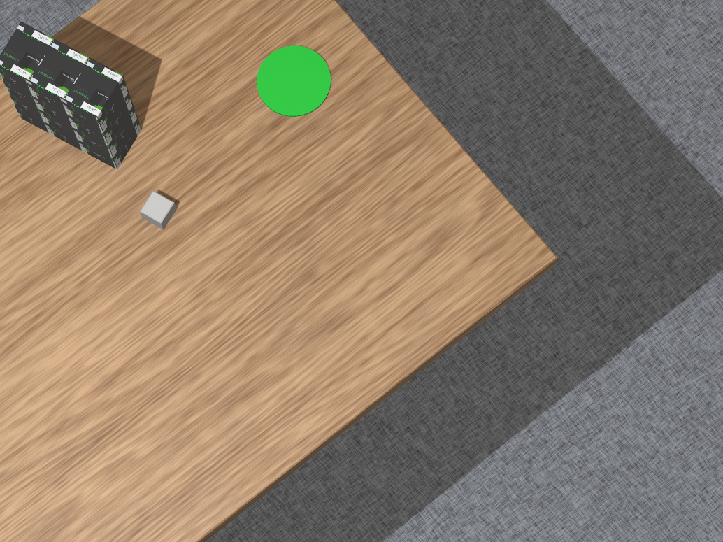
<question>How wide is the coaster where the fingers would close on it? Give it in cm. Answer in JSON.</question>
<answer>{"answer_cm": 10}</answer>
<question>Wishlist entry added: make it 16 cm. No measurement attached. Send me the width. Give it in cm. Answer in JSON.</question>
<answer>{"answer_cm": 10}</answer>
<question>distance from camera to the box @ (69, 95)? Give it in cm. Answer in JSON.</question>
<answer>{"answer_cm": 368}</answer>
